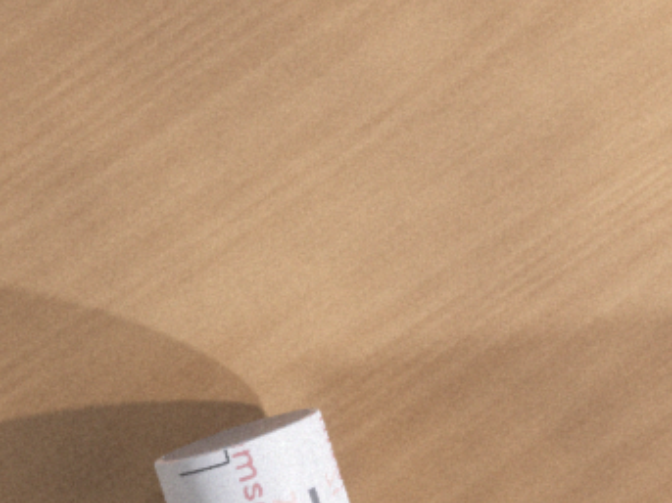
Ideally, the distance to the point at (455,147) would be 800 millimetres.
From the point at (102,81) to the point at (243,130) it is 30 millimetres.
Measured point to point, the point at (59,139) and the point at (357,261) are 66 millimetres apart.
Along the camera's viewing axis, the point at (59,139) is 229 millimetres out.
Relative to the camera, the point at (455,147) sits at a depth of 229 millimetres.
